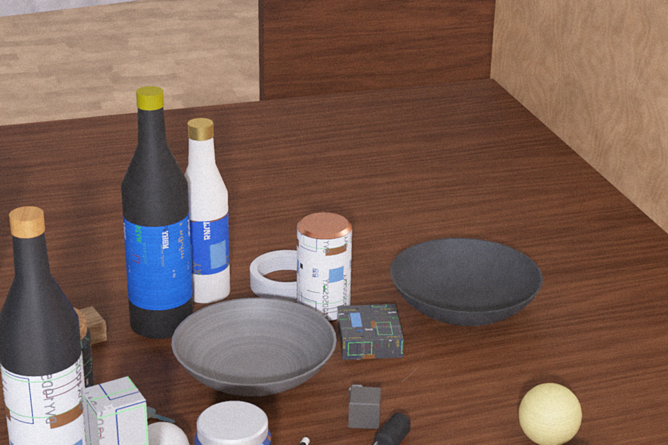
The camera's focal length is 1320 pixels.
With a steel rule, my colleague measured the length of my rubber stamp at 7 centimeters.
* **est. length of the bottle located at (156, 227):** 31 centimeters
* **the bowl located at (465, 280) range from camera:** 171 centimeters
